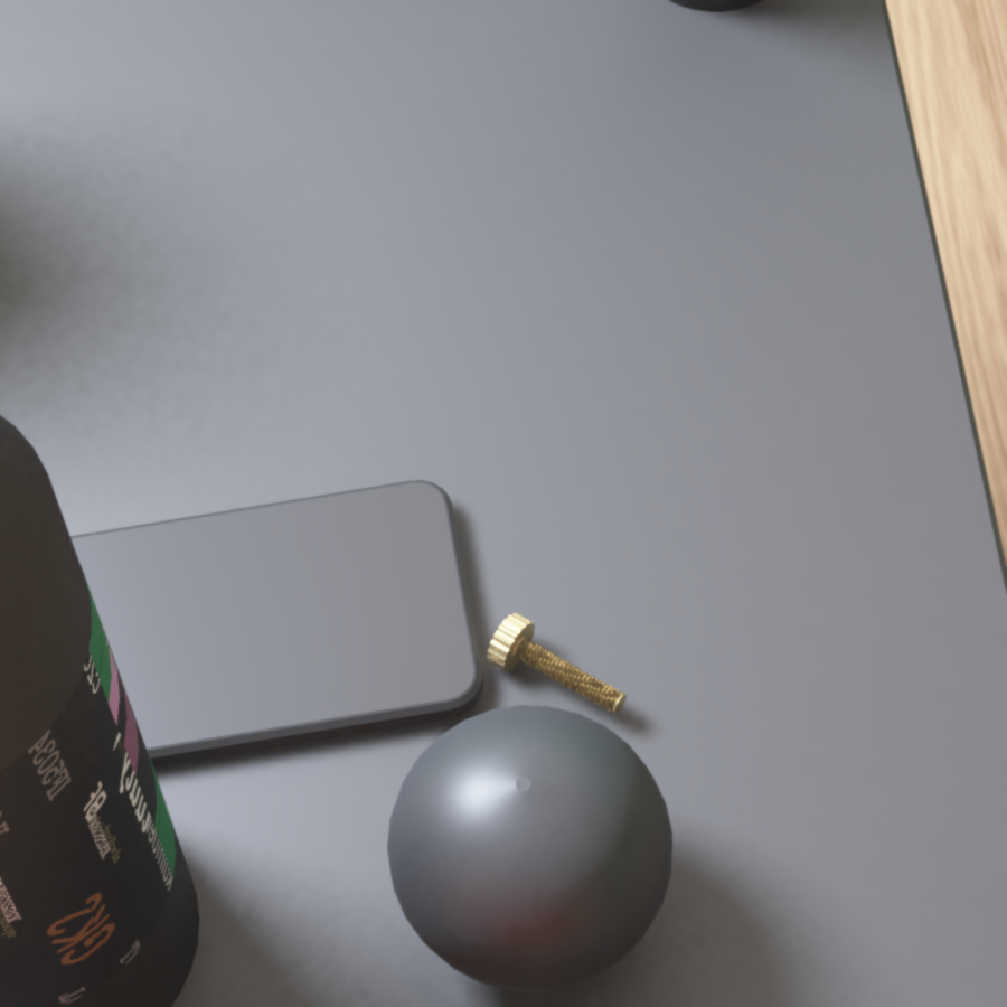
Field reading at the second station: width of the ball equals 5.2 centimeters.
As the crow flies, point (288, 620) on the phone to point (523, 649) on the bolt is 4.9 centimeters.
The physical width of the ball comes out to 5.2 centimeters.
